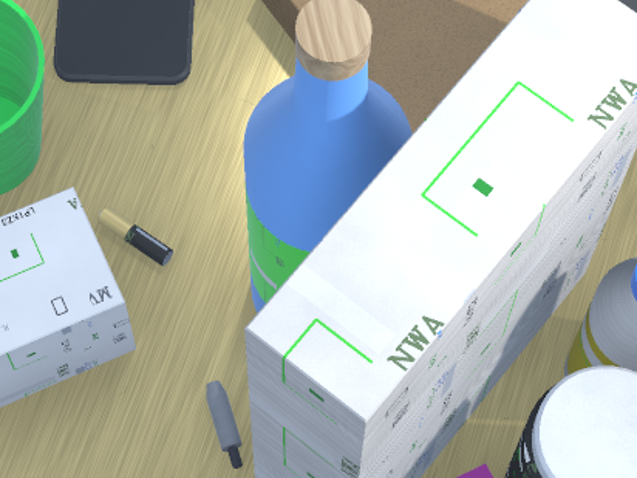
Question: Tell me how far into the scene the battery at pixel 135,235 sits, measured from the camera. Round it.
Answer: 1.04 m

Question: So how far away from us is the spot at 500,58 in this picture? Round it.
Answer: 0.79 m

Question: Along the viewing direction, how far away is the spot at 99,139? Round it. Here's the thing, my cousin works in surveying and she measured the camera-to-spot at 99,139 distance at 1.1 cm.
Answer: I think there's been a mix-up: it looks like 1.07 m, not 1.1 cm.

